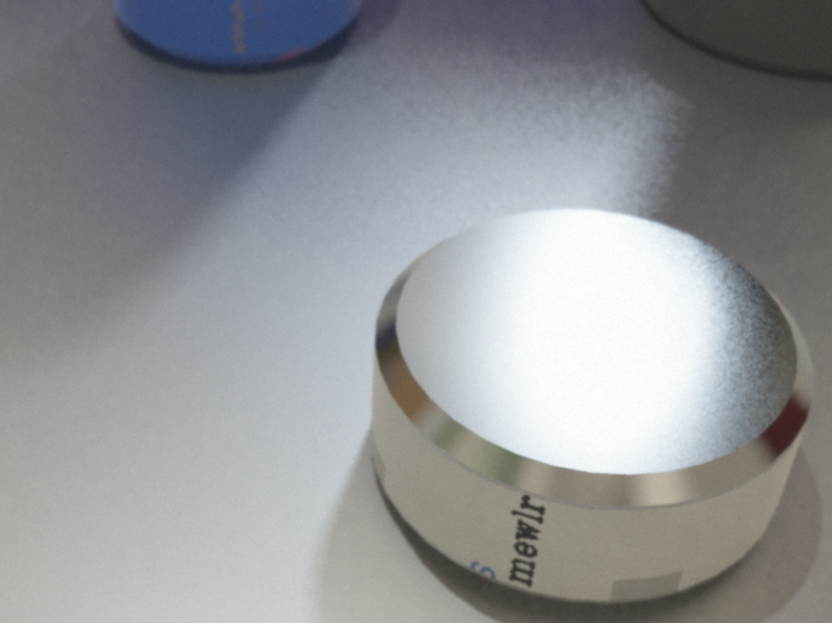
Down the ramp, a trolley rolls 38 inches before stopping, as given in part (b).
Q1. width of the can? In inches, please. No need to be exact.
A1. Around 3 inches.

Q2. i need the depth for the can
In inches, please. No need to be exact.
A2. Around 10 inches.

